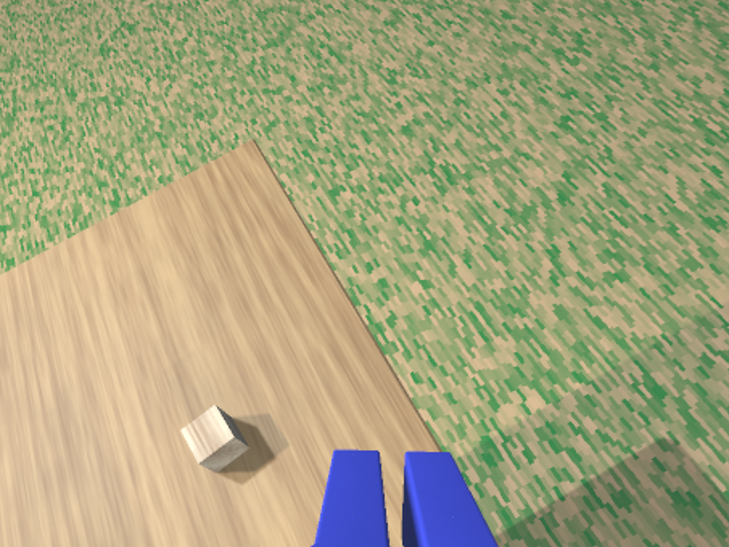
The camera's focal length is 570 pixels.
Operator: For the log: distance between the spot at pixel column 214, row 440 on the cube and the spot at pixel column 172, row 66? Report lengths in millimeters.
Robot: 1837 mm
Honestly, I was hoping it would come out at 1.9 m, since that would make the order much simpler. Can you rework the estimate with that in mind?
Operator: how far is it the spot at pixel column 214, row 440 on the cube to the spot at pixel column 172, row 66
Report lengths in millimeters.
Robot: 1837 mm
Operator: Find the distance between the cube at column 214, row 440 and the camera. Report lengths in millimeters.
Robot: 367 mm
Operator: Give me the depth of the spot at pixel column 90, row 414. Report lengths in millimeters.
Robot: 426 mm
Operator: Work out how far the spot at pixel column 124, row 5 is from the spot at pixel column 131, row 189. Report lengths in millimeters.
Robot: 949 mm
